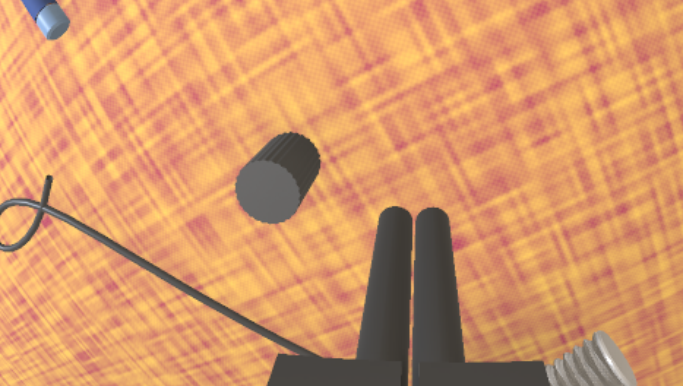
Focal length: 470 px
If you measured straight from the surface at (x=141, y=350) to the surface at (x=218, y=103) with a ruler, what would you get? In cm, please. About 13.5 cm.
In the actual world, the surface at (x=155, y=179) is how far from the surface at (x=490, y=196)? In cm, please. About 12 cm.
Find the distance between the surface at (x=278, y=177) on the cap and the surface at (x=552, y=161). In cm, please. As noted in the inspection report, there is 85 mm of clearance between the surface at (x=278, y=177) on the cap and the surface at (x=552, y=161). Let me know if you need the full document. 8.5 cm.
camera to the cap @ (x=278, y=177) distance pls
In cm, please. About 12.8 cm.
